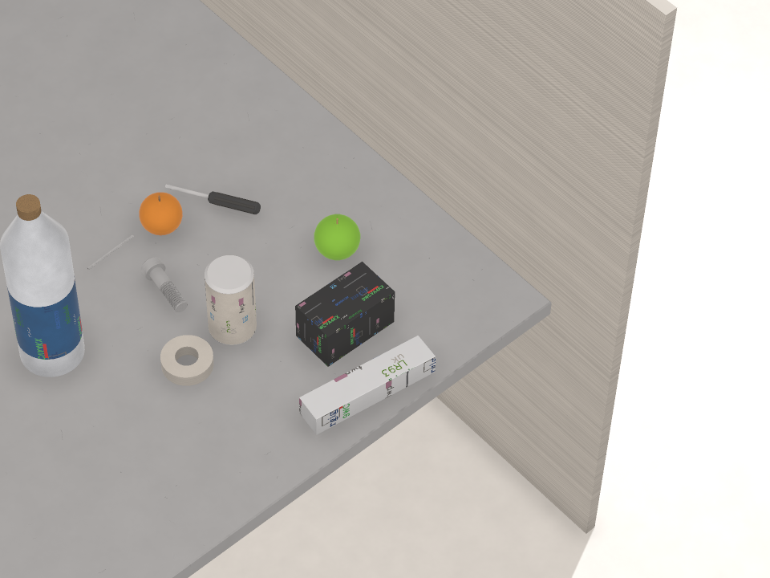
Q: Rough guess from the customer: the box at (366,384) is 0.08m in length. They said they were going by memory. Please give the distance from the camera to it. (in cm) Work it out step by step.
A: Real span ≈ 19.6 cm
Endpoints: (304, 418), (430, 350)
Span in pixels = √((430 − 304)² + (418 − 350)²) = 143 px
Focal length ≈ 2340 px
Distance = focal length × real span / span in pixels = 2340 × 19.6 / 143 = 320.7 cm
